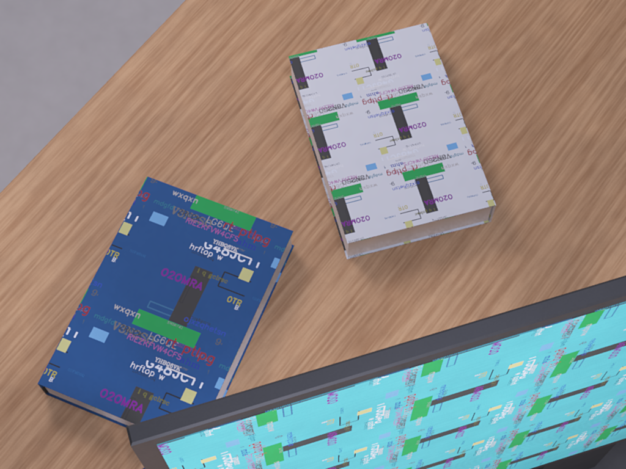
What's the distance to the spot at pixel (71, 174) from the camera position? about 102.3 centimeters
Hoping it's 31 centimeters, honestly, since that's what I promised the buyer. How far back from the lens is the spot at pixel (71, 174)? about 102.3 centimeters
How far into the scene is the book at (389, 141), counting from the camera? about 99.4 centimeters
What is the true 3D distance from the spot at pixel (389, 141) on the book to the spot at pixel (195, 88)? about 19 centimeters
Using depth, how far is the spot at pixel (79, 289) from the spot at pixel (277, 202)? about 18.3 centimeters
